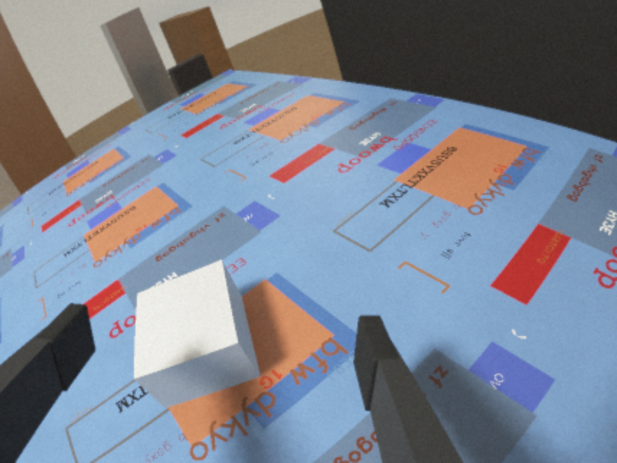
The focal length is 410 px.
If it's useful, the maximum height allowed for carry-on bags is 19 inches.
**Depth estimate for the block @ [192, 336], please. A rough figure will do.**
around 6 inches

